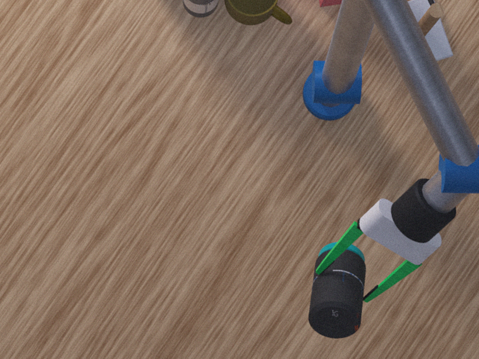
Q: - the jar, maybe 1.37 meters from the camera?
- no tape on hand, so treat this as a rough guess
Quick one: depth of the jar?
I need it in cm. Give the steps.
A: Real size: about 12.8 cm
Edge pixels: (332, 337), (343, 252)
Size in the image = sqrt((343 - 332)^2 + (337 - 252)^2) = 86 px
Focal length: about 1790 px
Distance = focal length * real size / size in the image = 1790 * 12.8 / 86 = 266.4 cm
